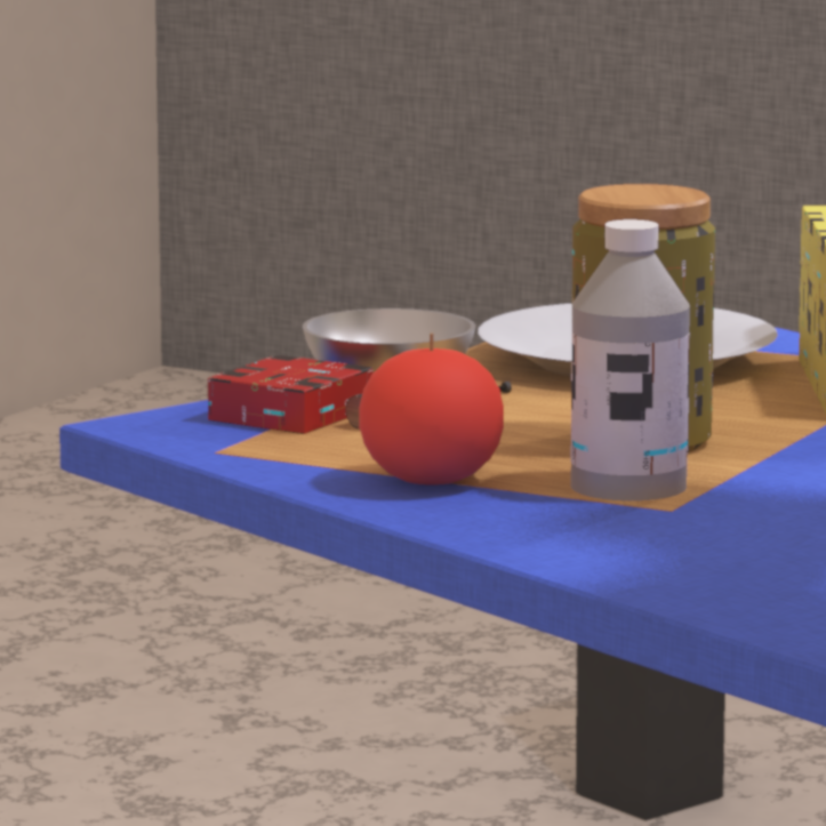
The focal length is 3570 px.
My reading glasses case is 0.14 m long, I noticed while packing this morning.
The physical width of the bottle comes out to 0.07 m.
